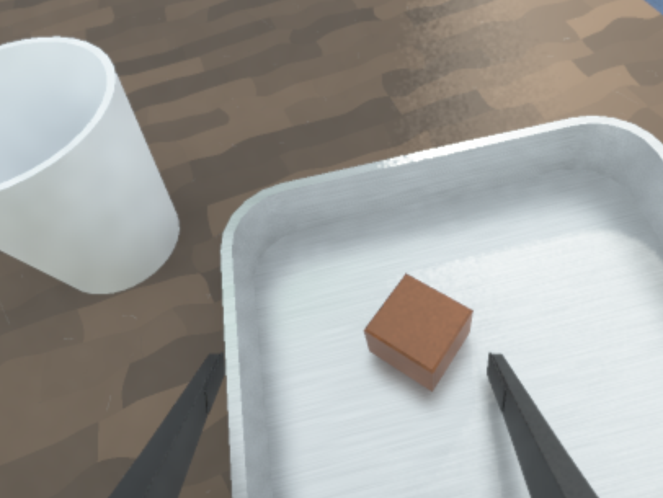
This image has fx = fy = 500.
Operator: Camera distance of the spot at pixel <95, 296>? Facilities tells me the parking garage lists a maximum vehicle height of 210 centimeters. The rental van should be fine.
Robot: 24.7 centimeters
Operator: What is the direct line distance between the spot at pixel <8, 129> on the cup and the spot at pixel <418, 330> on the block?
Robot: 19.9 centimeters
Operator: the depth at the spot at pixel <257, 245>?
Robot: 23.3 centimeters
